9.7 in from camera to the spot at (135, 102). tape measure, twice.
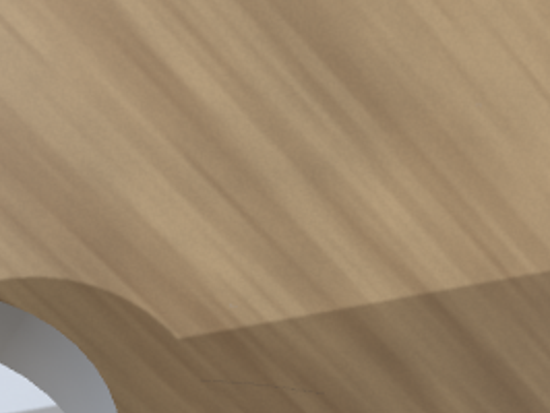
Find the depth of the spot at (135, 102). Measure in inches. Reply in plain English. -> Using the given value, 9.7 in.
